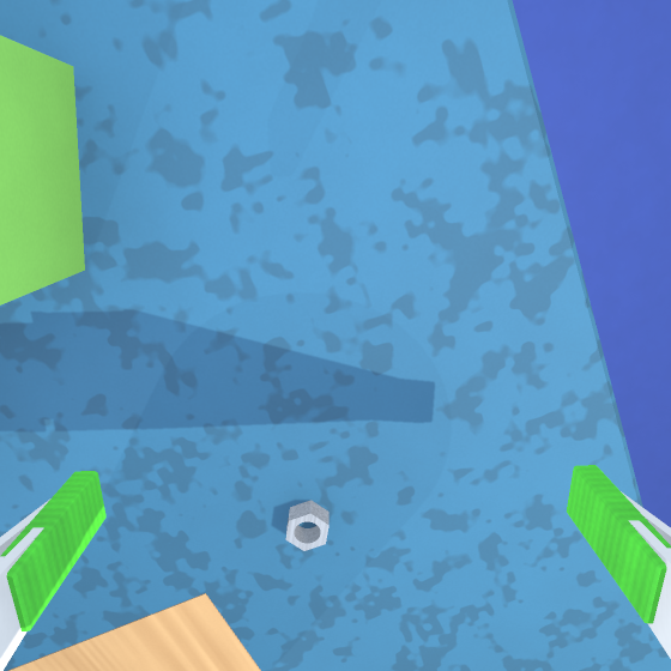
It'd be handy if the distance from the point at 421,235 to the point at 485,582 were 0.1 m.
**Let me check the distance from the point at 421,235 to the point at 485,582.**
approx. 0.125 m

